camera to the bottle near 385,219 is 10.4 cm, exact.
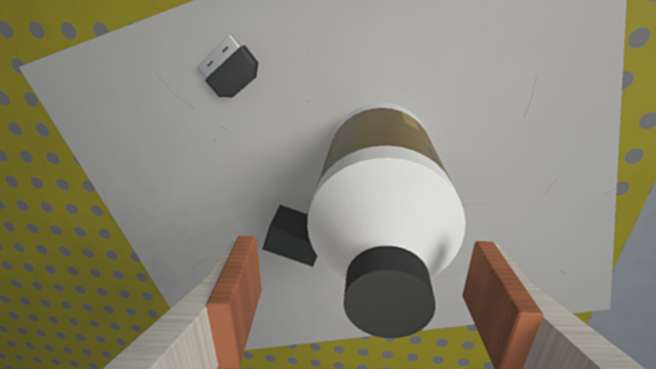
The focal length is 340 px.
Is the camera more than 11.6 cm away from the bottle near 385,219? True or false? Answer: false
